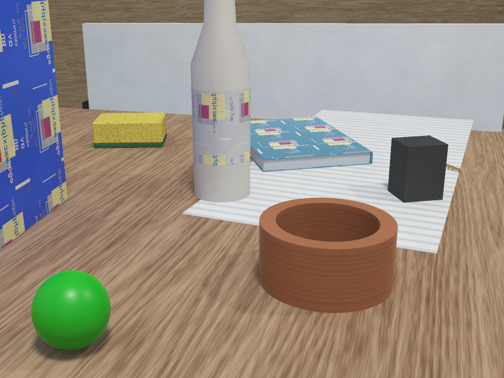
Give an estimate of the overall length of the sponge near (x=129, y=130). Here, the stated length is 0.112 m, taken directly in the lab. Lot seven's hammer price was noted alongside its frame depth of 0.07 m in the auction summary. The stated value is 0.112 m.
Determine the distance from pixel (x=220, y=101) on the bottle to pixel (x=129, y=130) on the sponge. Straight line: 0.296 m.
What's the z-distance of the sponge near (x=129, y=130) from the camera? 0.937 m from the camera.
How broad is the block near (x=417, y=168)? 0.06 m
